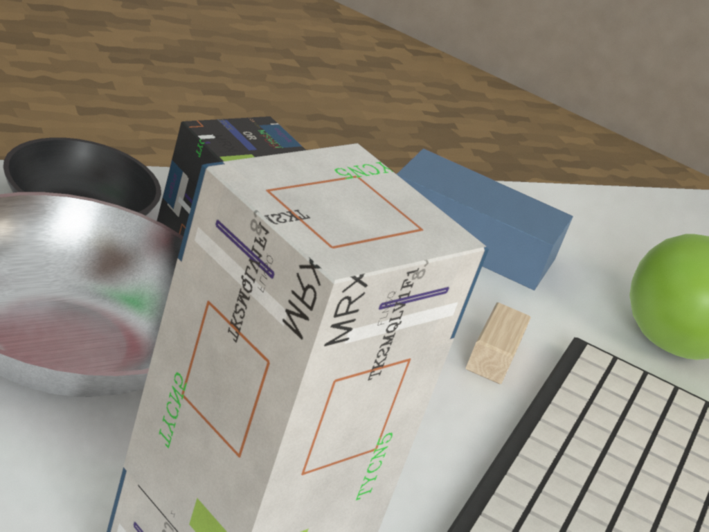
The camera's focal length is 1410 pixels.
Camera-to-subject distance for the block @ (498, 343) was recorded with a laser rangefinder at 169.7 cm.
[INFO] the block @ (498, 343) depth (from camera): 169.7 cm
